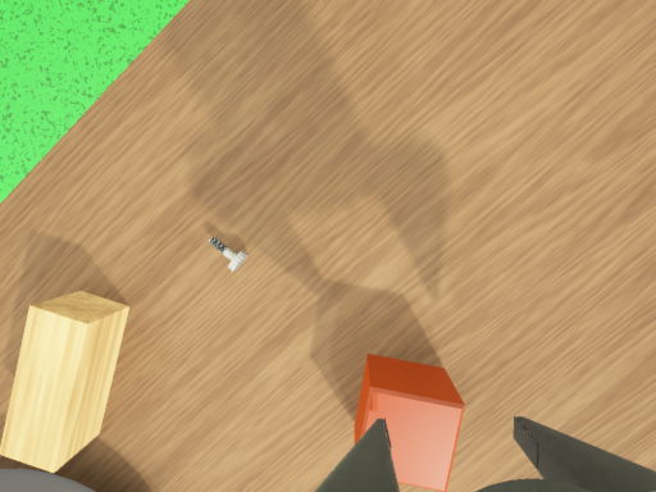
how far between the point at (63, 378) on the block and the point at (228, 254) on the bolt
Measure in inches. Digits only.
3.8
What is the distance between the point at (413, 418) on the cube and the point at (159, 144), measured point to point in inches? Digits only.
7.3
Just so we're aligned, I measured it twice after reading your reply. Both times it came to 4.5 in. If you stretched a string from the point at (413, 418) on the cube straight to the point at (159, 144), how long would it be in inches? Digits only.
4.5
